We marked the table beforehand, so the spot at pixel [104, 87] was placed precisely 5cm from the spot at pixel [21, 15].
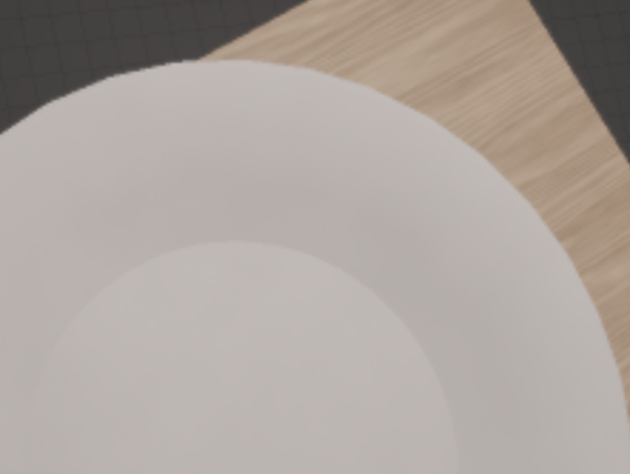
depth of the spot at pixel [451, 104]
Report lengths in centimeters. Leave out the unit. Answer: 46
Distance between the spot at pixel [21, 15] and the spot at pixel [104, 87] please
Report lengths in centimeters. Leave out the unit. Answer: 5
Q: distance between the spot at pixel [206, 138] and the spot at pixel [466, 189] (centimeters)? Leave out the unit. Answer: 9
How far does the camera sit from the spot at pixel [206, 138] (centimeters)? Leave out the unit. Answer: 40
